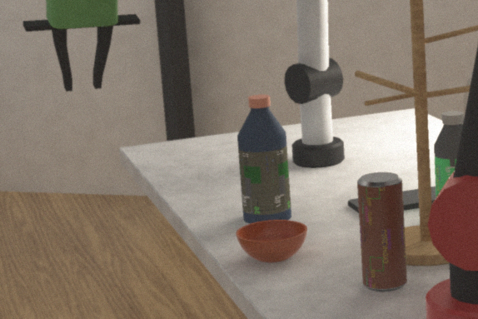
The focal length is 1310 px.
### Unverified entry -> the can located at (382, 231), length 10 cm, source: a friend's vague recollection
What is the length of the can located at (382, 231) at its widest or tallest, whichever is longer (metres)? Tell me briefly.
About 0.14 m, I think.

